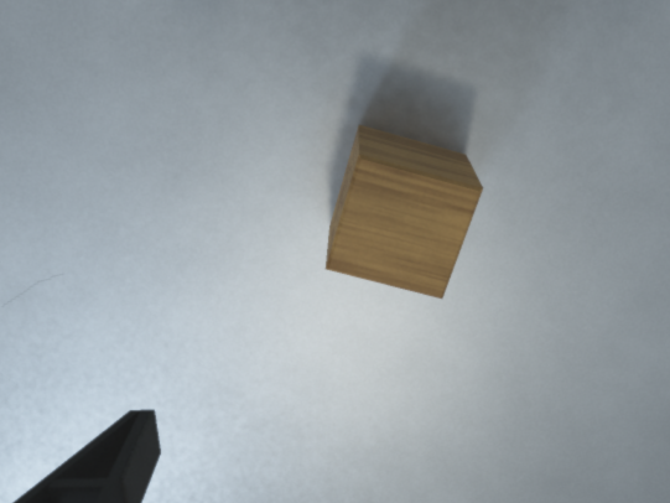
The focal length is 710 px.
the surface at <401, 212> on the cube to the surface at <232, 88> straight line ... 2.3 inches
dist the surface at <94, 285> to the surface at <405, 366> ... 3.8 inches
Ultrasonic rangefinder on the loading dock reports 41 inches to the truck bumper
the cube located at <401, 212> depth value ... 6.6 inches
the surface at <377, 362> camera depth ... 8.6 inches
